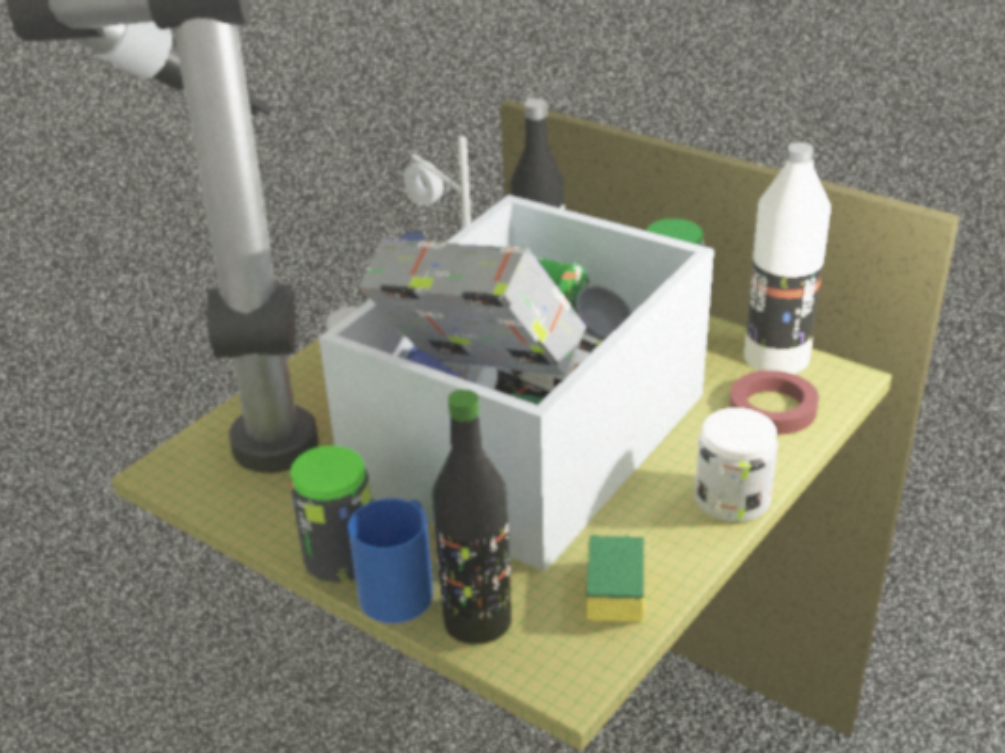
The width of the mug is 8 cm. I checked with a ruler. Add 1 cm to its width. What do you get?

9 cm

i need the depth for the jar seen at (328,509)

143 cm

